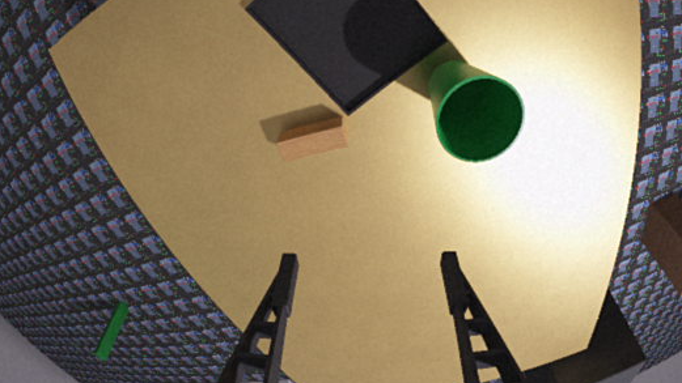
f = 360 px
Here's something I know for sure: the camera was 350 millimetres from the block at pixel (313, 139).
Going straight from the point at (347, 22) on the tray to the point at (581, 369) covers 913 millimetres.
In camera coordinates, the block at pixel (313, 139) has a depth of 350 millimetres.
